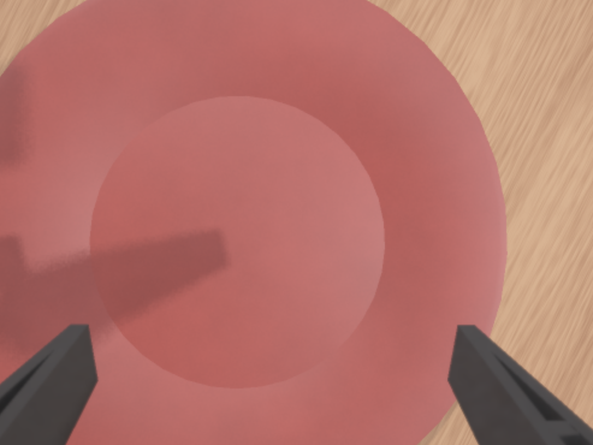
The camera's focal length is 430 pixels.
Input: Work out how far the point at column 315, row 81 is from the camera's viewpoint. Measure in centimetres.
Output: 15.9 centimeters
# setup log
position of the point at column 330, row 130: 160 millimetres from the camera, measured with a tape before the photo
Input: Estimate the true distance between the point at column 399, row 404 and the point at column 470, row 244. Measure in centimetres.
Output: 6.3 centimeters
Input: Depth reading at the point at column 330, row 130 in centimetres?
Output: 16 centimeters
